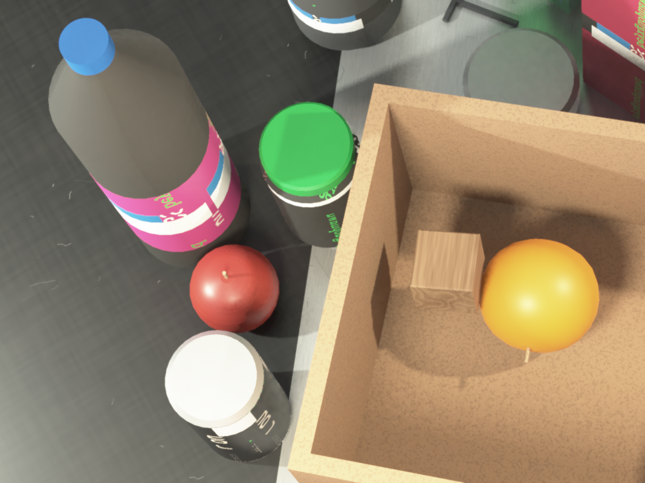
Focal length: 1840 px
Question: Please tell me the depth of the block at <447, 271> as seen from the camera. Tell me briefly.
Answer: Around 1.23 m.

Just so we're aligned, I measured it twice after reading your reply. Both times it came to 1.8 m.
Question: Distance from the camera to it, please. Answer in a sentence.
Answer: The answer is 1.8 m.

